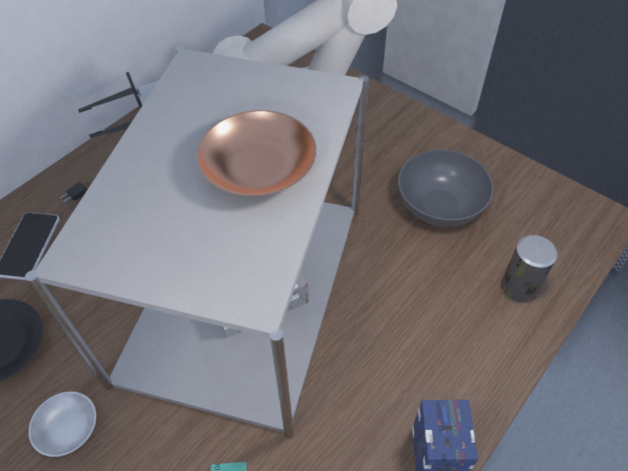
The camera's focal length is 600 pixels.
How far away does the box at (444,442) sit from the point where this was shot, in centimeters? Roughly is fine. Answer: 82 centimetres.
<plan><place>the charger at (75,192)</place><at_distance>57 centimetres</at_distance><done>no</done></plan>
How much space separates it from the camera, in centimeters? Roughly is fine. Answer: 123 centimetres.
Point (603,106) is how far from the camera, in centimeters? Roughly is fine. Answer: 238 centimetres.
